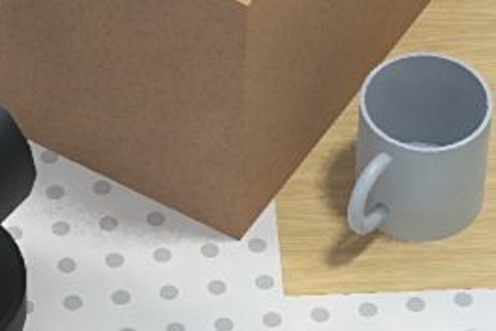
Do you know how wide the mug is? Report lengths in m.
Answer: 0.08m.
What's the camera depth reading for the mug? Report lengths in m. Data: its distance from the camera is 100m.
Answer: I think there's been a mix-up: it looks like 2.64m, not 100m.
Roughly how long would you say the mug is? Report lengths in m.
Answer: 0.12m.
